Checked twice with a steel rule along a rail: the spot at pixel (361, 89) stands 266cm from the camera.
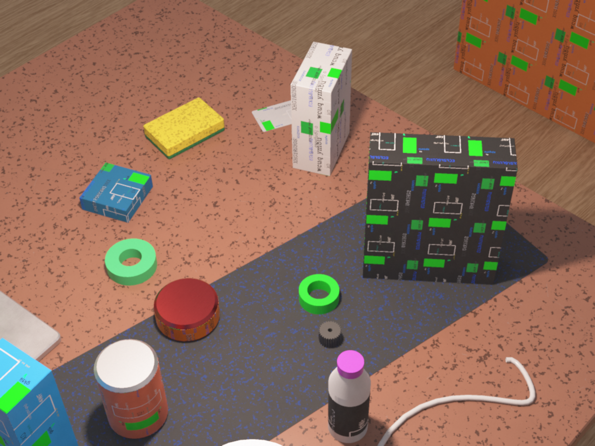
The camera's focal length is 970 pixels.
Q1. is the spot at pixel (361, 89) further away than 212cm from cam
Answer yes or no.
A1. Yes.

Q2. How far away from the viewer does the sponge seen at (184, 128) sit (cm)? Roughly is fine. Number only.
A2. 152

